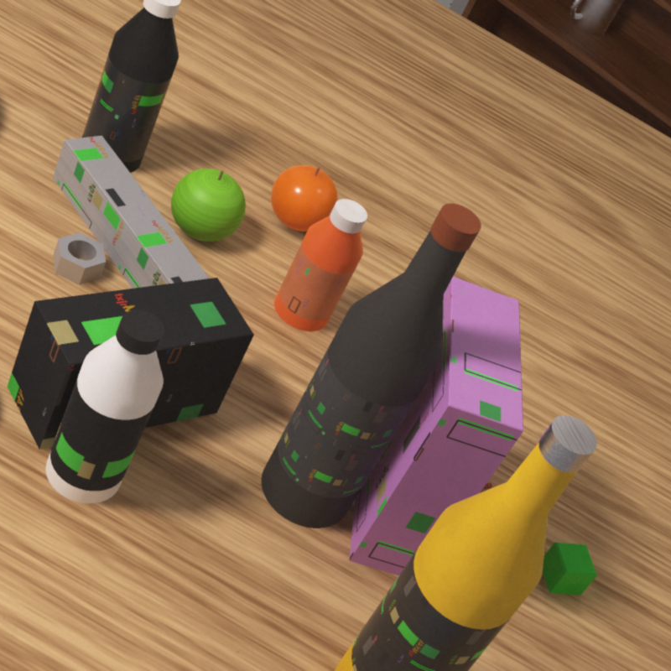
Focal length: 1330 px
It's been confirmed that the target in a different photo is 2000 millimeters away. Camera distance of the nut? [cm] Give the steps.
Physical span: about 4.2 cm
Endpoints: (56, 248), (103, 268)
Span in pixels = sqrt((103 - 56)^2 + (268 - 248)^2) = 51 px
Distance = focal length * physical span / span in pixels = 1330 * 4.2 / 51 = 109.5 cm
